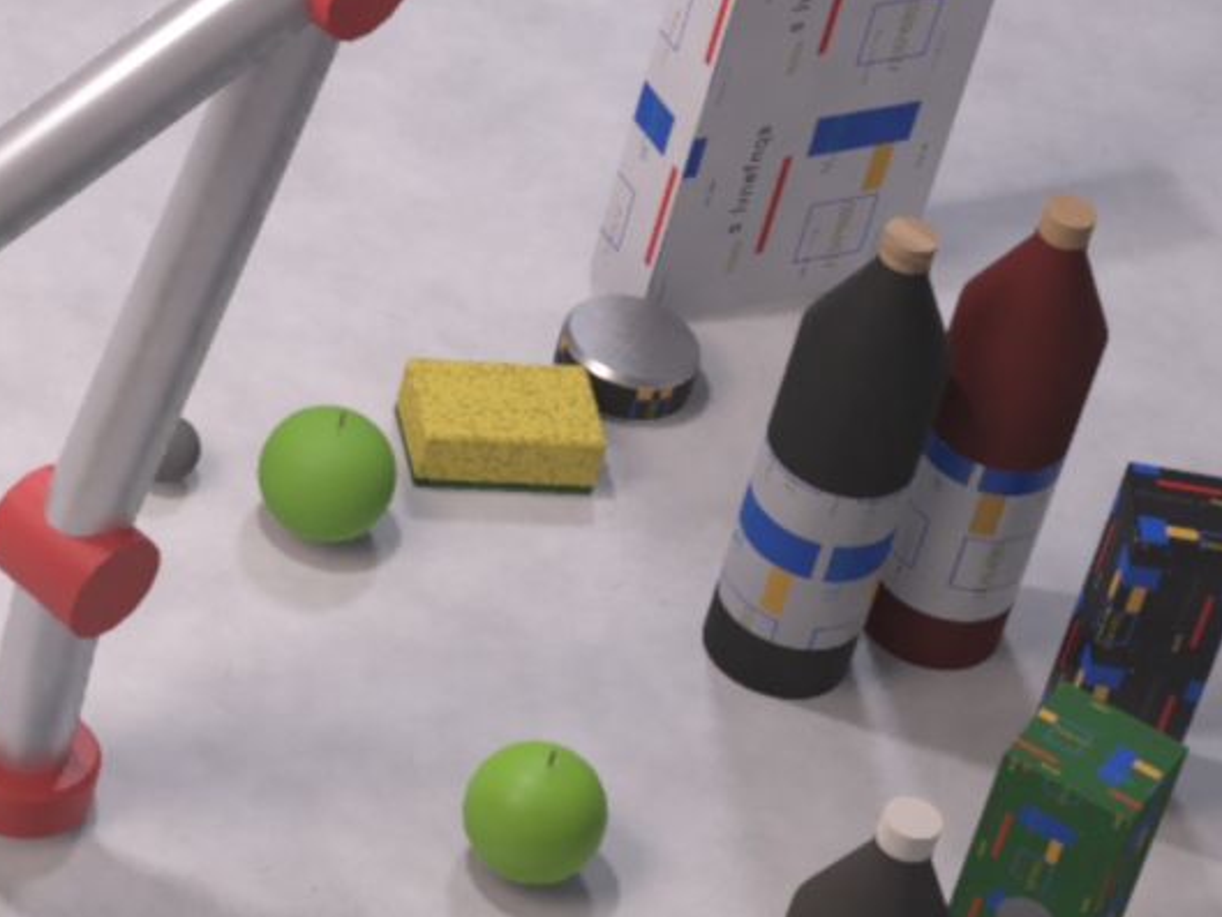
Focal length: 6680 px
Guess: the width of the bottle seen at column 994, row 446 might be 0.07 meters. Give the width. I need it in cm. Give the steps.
Depth ≈ 377.7 cm
Opposite edges: (940, 412), (1067, 454)
Size in pixels = sqrt((1067 - 940)^2 + (454 - 412)^2) = 134 px
Actual size = depth * size in pixels / focal length = 377.7 * 134 / 6680 = 7.6 cm
